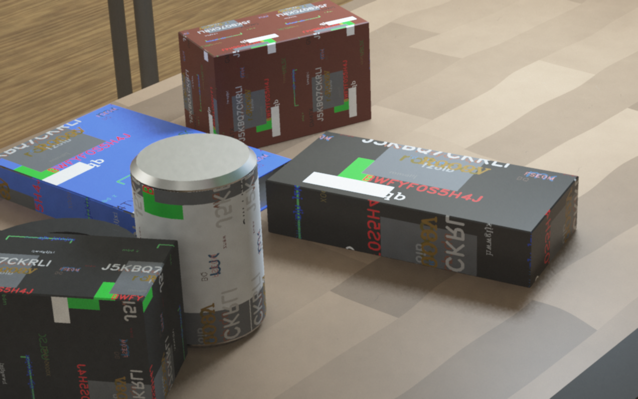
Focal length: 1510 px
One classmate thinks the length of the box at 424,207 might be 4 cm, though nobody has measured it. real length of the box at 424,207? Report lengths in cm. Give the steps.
Depth ≈ 100.1 cm
Opposite edges: (265, 180), (570, 234)
Apparent span = √((570 - 265)² + (234 - 180)²) = 310 px
Actual span = depth · apparent span / focal length = 100.1 · 310 / 1510 = 20.6 cm
